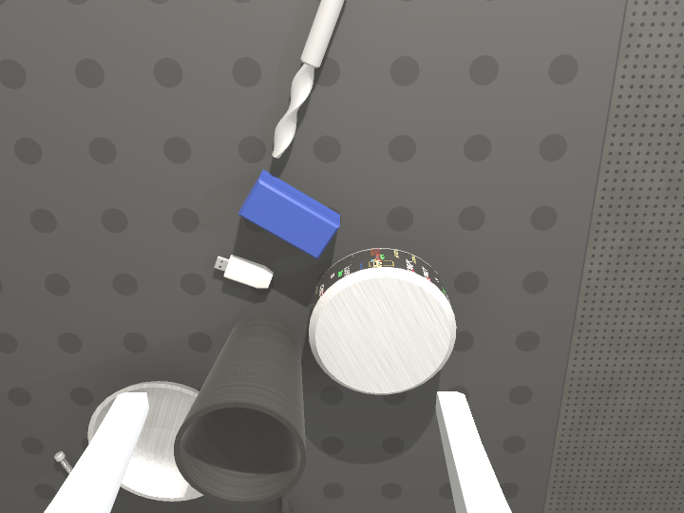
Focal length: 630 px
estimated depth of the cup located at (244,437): 36 centimetres
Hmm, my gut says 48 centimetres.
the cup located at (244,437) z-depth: 36 centimetres
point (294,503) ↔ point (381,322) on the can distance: 18 centimetres
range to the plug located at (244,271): 37 centimetres
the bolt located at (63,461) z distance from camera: 44 centimetres
